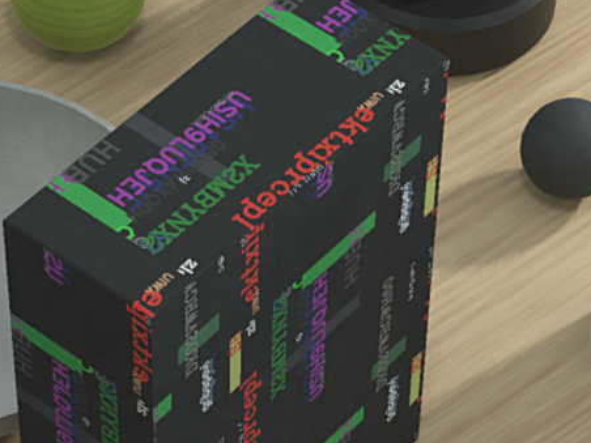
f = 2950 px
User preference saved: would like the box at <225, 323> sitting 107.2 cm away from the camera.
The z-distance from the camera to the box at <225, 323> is 96.7 cm.
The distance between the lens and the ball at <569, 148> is 121.5 cm.
